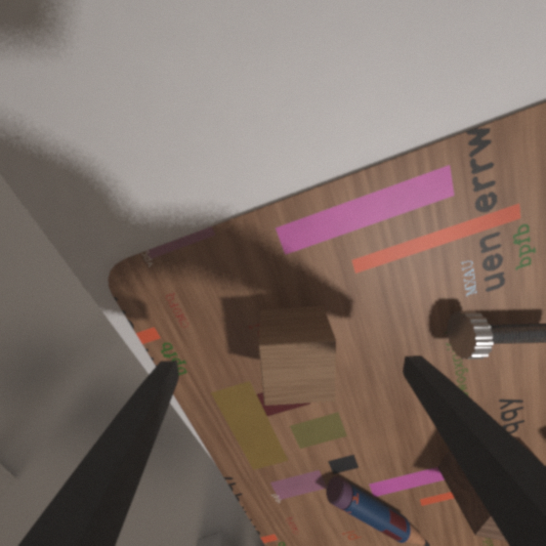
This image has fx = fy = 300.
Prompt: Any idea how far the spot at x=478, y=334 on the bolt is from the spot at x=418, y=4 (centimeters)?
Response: 14.2

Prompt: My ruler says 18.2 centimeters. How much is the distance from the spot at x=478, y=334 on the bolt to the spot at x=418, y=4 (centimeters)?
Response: 18.2

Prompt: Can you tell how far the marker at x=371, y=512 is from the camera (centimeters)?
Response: 25.2

